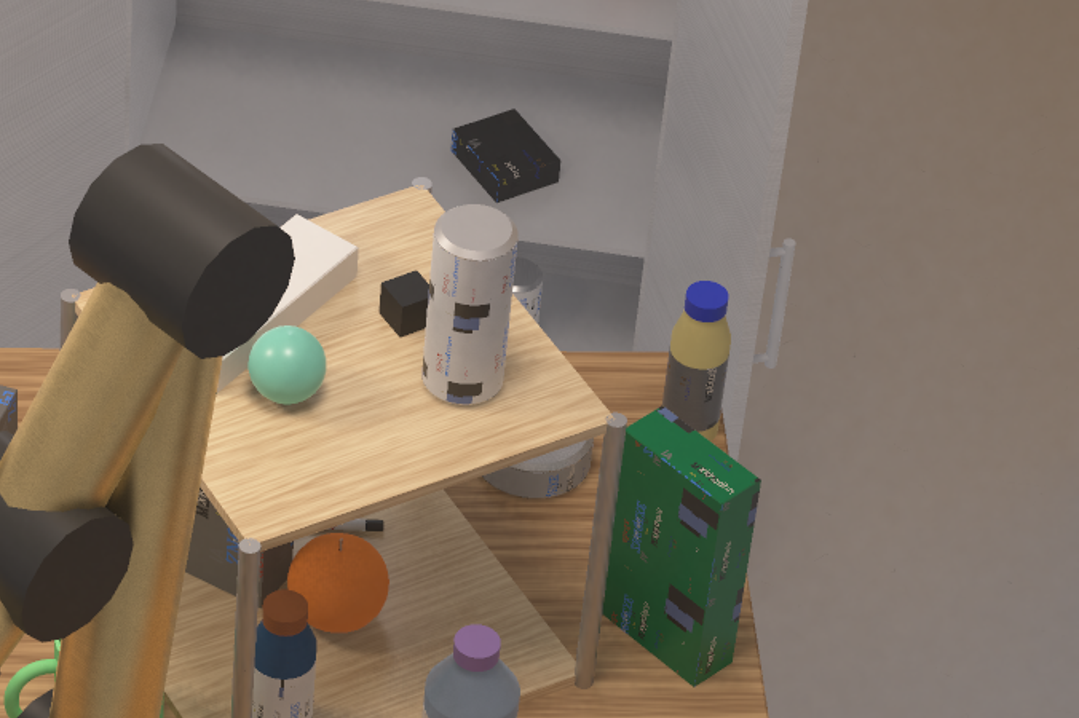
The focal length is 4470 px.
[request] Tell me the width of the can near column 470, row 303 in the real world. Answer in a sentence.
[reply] Width-wise, the can near column 470, row 303 comes in at 0.05m.
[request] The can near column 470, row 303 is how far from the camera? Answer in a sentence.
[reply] The distance from the camera to the can near column 470, row 303 is 2.83m.
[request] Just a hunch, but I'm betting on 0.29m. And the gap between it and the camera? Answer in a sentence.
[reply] The camera sees the can near column 470, row 303 at a depth of 2.83m.
